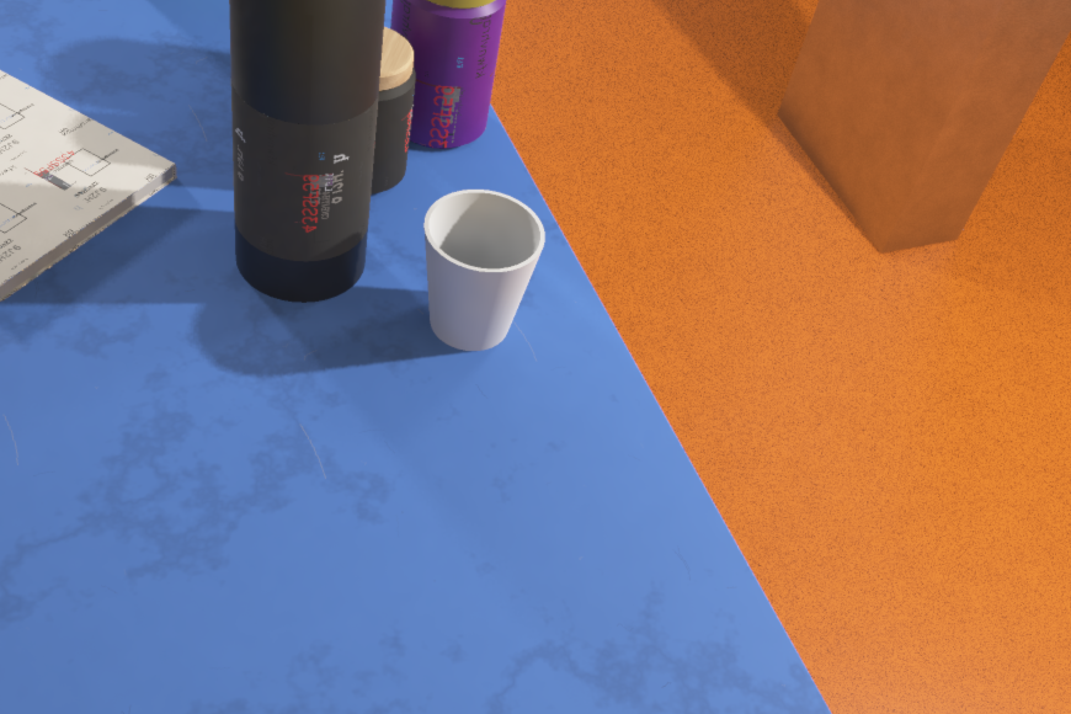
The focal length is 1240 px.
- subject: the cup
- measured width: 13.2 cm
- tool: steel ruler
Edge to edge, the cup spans 13.2 cm.
